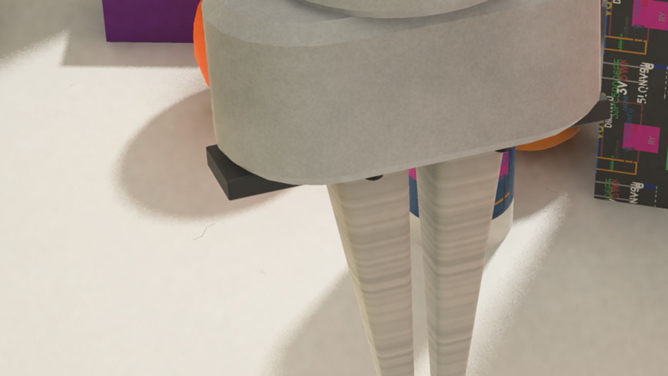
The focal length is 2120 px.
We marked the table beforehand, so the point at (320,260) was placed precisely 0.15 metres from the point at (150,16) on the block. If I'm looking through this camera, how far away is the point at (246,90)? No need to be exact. The depth is 0.4 metres.
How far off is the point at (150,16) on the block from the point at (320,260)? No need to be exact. From what you told me, 0.15 metres.
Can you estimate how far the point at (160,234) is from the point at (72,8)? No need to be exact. Straight line: 0.15 metres.
